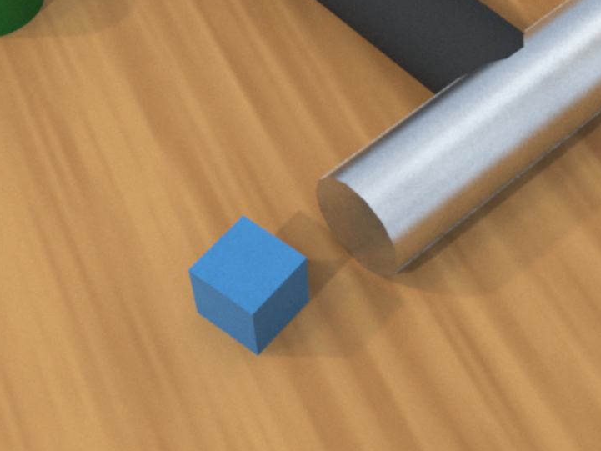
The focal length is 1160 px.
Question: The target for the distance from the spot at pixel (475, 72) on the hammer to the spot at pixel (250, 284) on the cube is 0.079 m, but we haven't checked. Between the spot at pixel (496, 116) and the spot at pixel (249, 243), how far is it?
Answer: Roughly 0.062 m.

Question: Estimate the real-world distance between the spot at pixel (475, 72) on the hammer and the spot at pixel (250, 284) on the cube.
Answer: Roughly 0.073 m.

